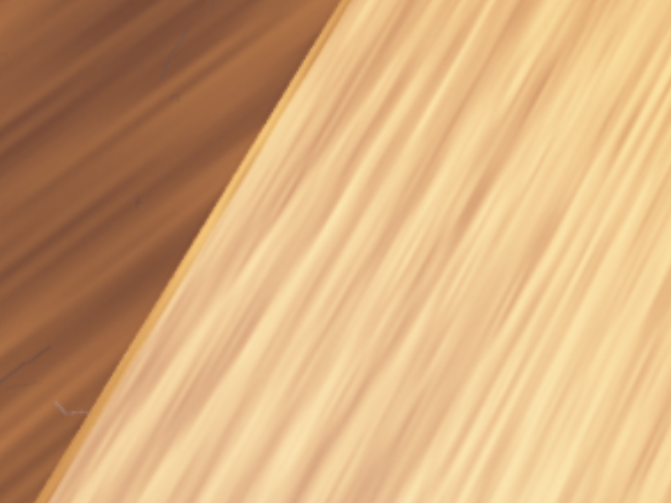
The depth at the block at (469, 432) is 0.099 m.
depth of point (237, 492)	0.098 m
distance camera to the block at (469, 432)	0.099 m
